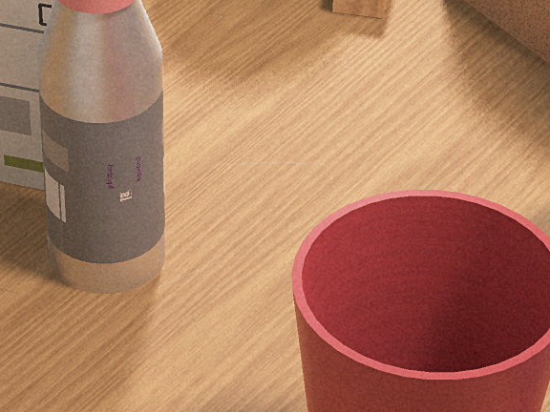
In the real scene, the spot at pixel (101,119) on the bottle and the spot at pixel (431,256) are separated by 133 mm, point to point.
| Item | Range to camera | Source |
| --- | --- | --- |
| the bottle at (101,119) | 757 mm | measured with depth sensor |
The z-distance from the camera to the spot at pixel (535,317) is 687 mm.
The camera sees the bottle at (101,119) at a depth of 757 mm.
